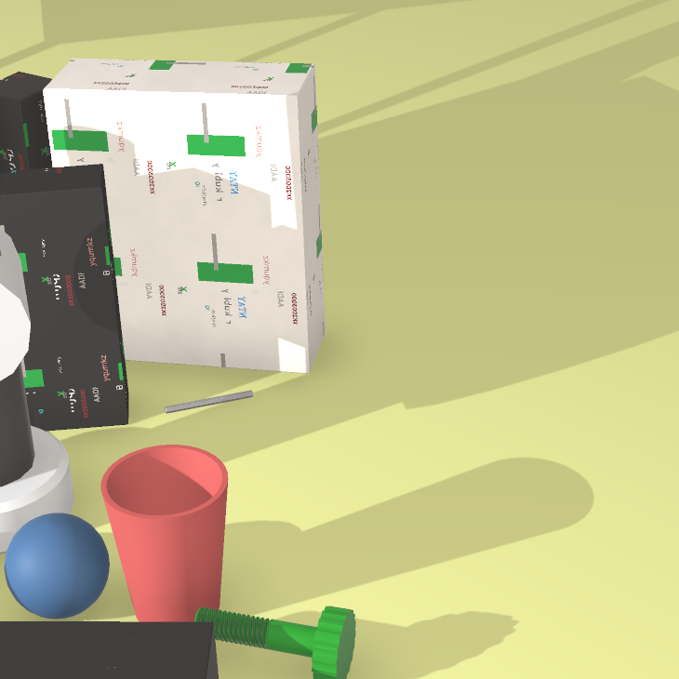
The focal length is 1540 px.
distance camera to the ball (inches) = 31.7
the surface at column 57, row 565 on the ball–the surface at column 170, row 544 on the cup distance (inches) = 2.6
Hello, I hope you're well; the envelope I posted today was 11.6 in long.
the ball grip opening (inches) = 2.2
